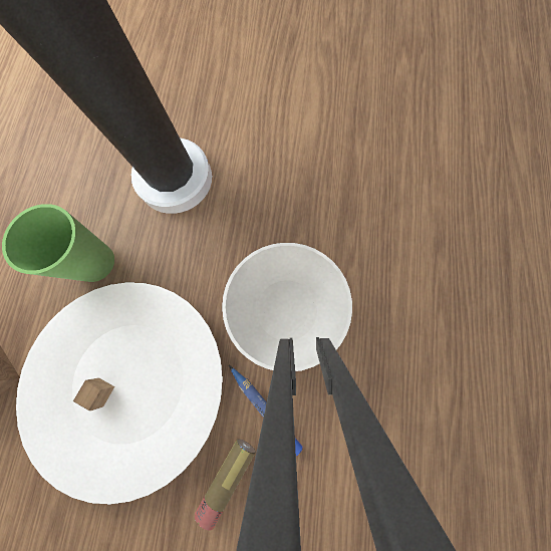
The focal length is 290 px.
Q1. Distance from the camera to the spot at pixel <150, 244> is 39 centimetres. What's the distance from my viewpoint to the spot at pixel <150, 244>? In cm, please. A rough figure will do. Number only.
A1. 39

